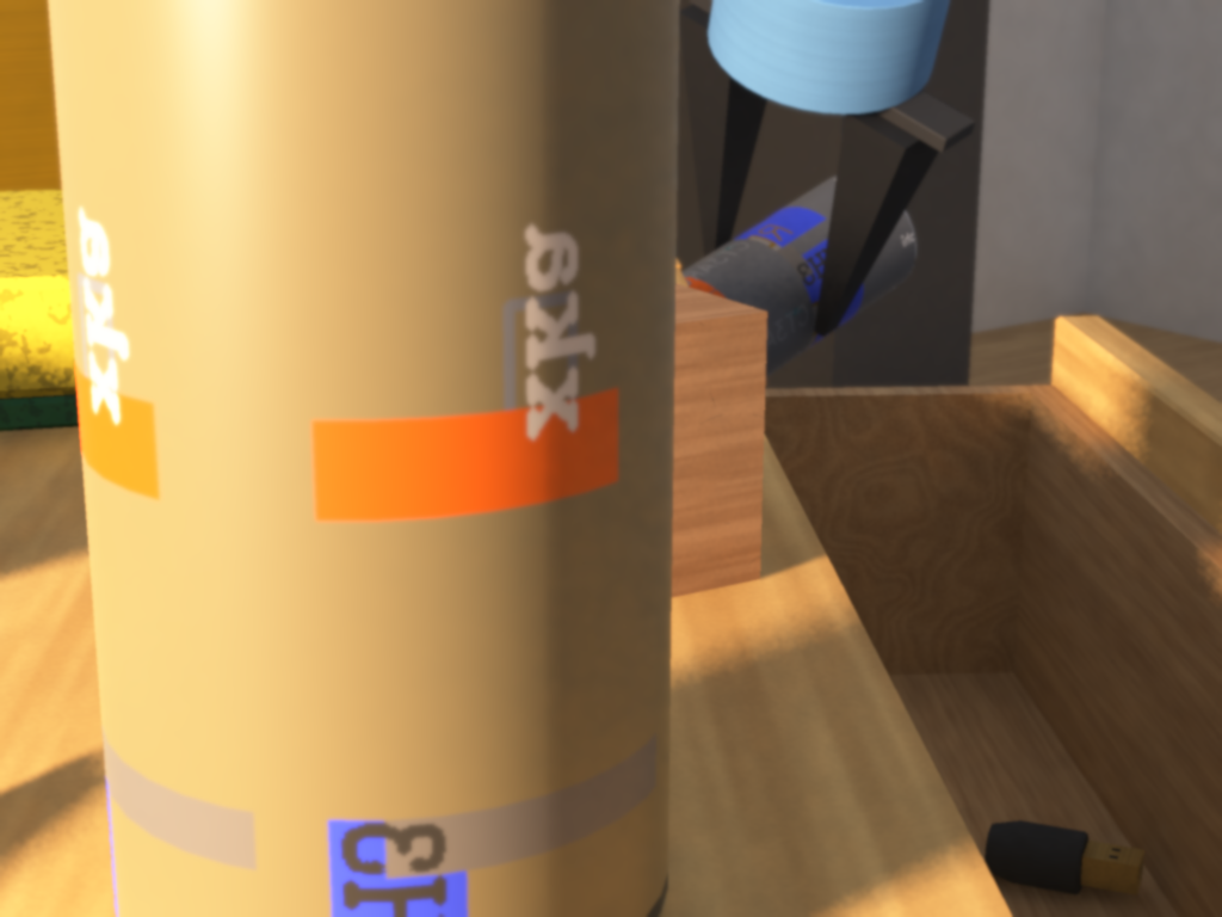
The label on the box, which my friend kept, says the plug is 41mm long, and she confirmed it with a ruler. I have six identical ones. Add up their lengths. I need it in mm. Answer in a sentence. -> That comes to 246mm.
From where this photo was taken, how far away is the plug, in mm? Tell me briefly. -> 534mm from the camera.
